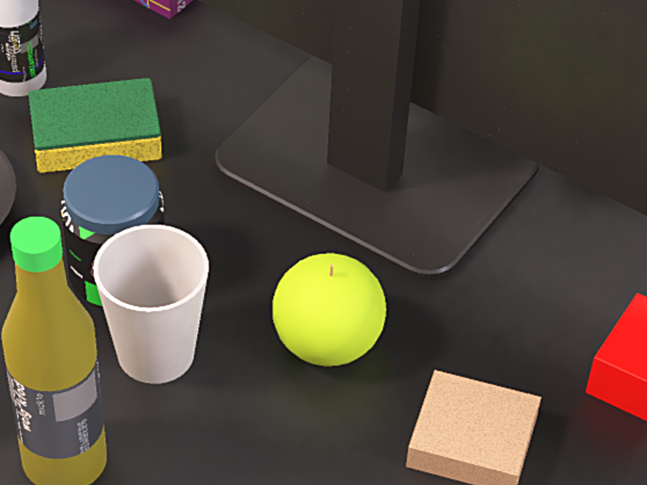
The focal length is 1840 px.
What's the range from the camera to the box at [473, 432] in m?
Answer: The depth is 1.27 m.
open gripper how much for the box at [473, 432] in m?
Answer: It measures about 0.08 m.
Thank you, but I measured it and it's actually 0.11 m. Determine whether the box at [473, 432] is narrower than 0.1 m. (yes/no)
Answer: No
